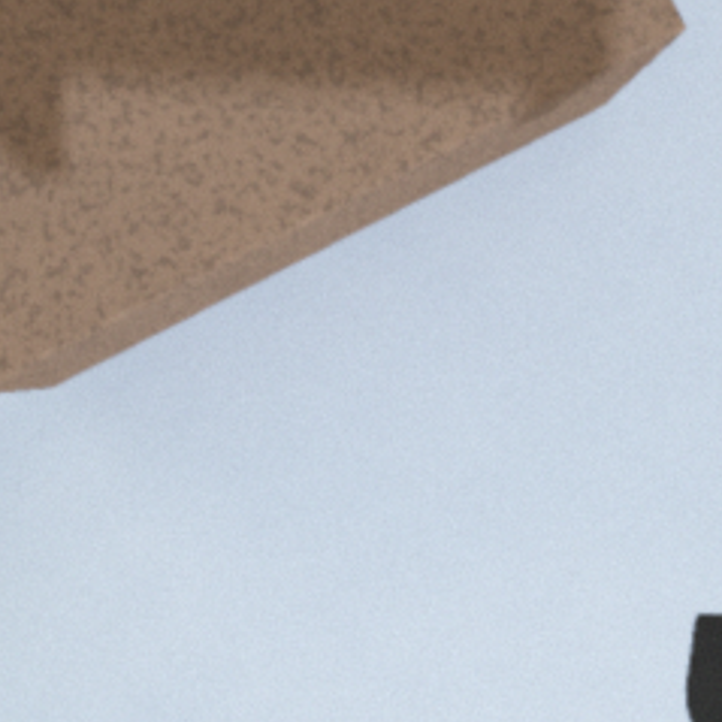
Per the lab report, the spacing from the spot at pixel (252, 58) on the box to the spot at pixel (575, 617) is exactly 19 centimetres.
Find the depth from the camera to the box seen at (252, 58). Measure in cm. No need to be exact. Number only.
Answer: 25
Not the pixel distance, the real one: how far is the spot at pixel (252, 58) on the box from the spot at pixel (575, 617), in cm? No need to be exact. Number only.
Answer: 19
